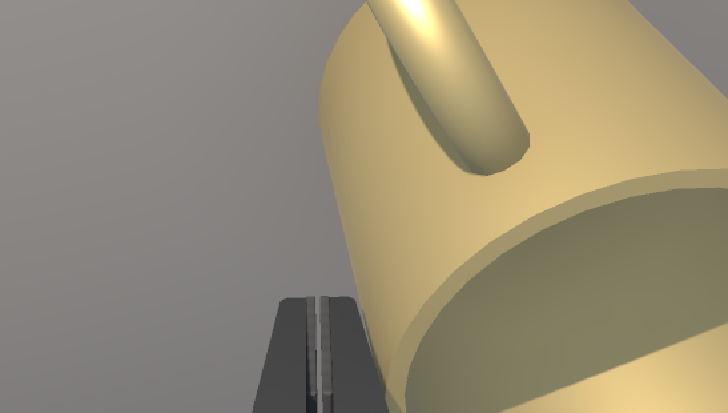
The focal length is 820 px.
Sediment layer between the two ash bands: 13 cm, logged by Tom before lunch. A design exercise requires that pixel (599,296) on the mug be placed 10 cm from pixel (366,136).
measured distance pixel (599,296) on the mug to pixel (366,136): 7 cm
